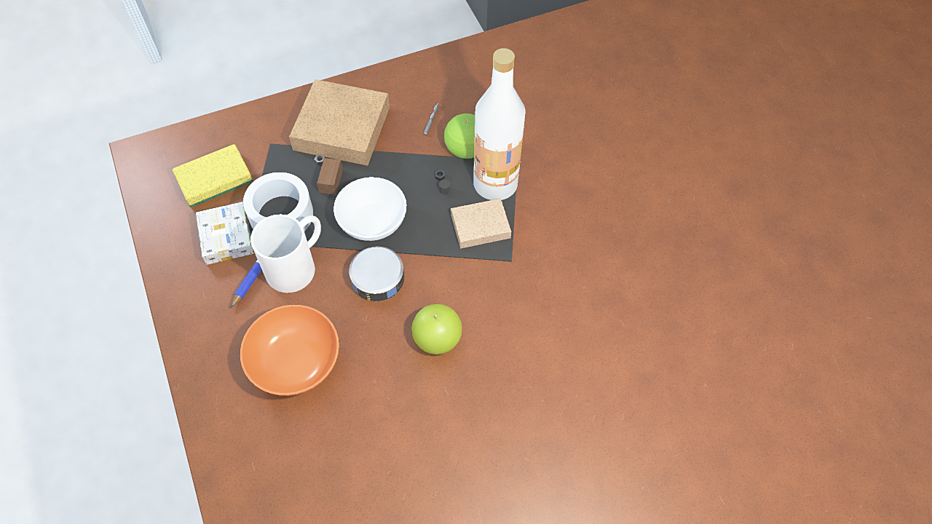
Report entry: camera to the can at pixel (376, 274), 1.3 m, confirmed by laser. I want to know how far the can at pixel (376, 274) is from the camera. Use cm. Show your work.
Distance = 130.0 cm (your figure)
Answer: 130.0 cm
